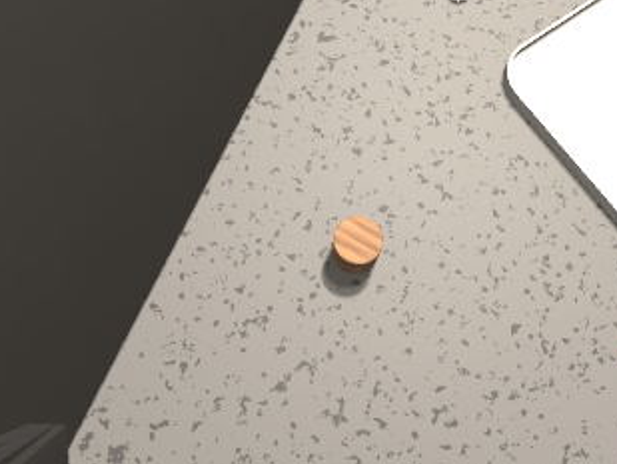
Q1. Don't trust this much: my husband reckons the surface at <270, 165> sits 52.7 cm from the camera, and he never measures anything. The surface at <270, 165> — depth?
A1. Approximately 41 cm.

